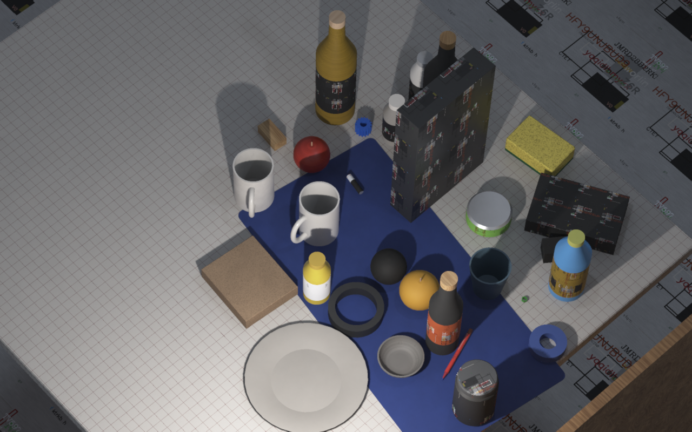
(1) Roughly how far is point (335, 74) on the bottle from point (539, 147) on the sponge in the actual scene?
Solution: The distance is about 1.4 feet.
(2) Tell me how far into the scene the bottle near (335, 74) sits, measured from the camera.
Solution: Looks like 13.7 feet.
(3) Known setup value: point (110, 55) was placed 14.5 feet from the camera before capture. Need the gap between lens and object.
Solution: That's 14.5 feet.
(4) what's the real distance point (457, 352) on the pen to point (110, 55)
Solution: Straight line: 3 feet.
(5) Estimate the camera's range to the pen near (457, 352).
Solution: The depth is 13.4 feet.
